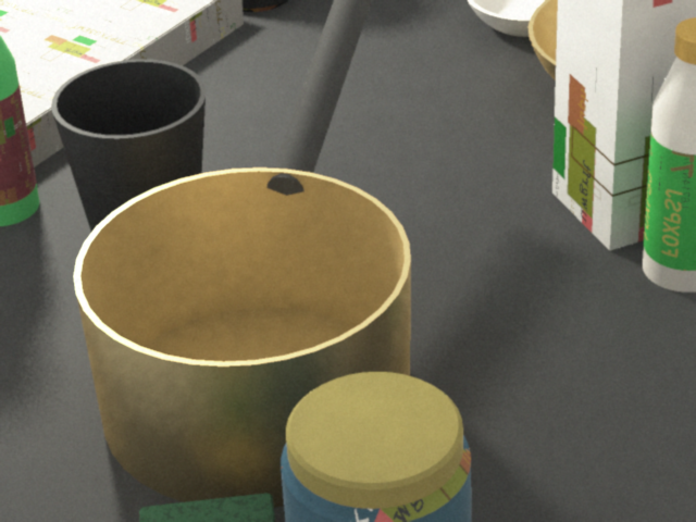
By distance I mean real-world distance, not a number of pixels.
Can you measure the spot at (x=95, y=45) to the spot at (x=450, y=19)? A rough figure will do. 26 cm
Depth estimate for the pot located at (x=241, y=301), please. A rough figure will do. 102 cm
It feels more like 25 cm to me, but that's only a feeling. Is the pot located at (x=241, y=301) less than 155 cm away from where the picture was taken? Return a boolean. true
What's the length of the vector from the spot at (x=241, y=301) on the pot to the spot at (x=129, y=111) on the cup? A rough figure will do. 15 cm
